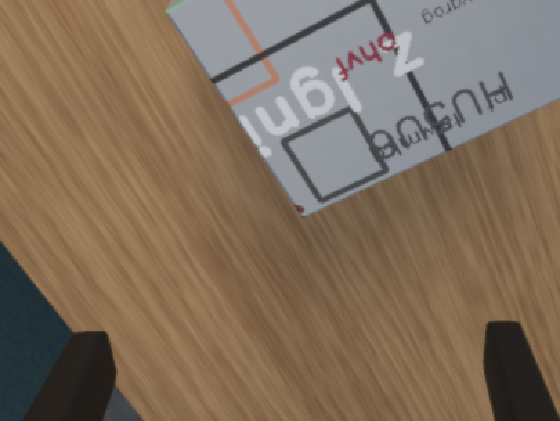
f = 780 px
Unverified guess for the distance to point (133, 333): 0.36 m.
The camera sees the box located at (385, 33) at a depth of 0.171 m.
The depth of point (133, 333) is 0.324 m.
